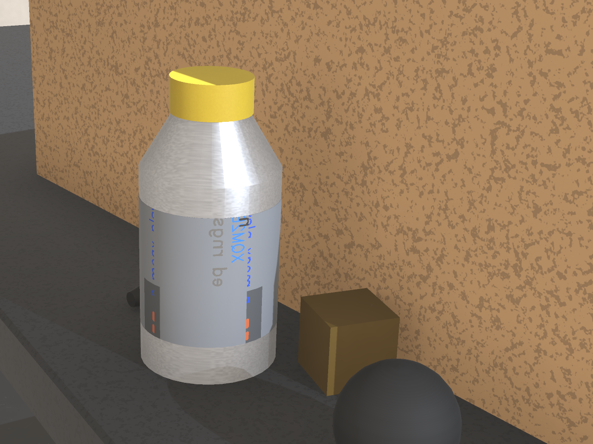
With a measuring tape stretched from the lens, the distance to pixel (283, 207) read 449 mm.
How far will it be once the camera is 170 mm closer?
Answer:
279 mm
